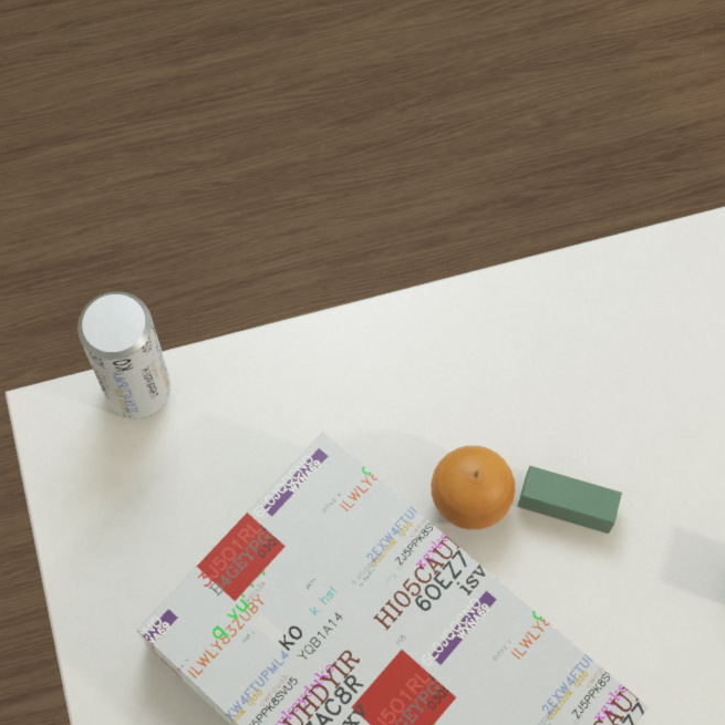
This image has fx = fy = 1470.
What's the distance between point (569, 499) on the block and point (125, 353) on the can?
Around 0.347 m.

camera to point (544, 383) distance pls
About 1.17 m.

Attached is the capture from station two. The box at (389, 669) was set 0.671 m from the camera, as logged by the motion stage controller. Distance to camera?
The depth is 0.671 m.

